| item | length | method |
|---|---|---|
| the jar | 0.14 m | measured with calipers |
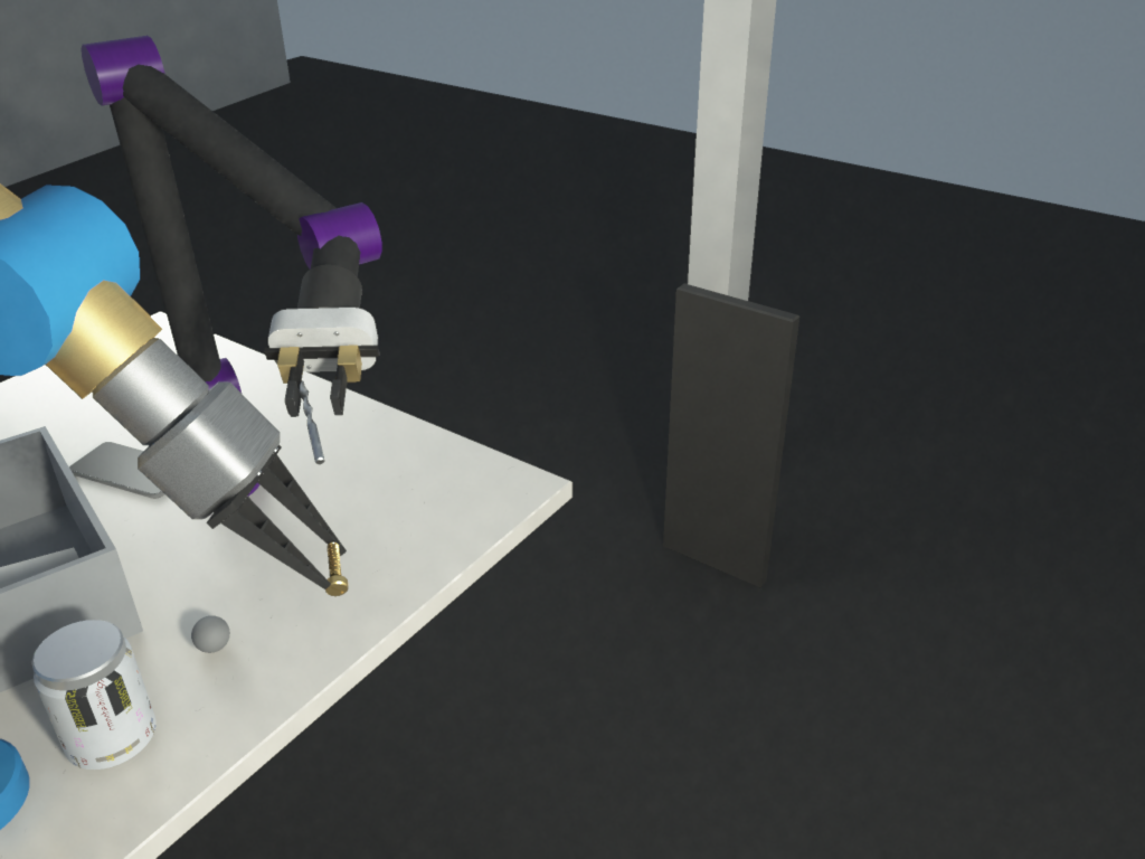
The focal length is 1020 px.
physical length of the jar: 0.14 m
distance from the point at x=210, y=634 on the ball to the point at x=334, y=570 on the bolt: 0.49 m
